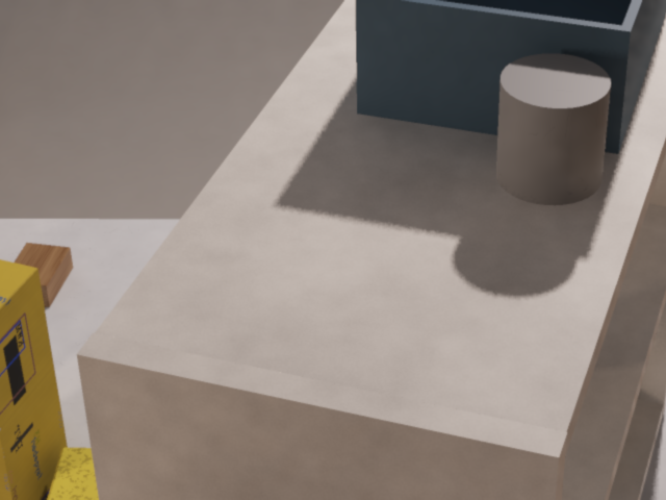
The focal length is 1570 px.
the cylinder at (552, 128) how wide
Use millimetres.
54 mm or so.
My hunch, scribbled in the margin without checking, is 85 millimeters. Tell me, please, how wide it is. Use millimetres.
My estimate is 54 mm.
